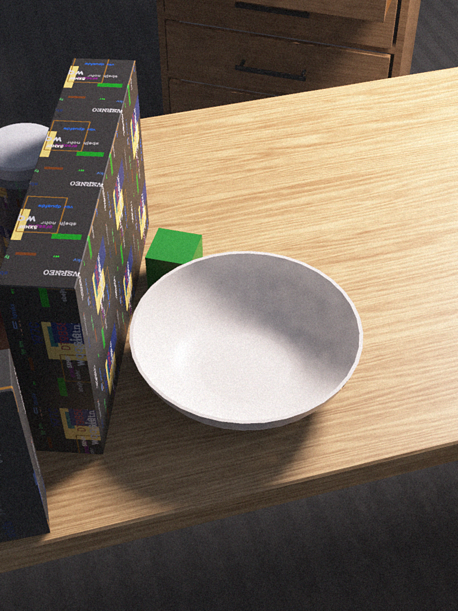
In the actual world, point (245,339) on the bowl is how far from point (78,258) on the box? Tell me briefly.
Around 9.4 in.
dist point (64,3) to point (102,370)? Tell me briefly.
Somewhere around 84.7 in.
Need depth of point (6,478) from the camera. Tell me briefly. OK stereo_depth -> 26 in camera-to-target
From what you told me, 26 in.
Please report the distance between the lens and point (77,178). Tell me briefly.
28.2 in.
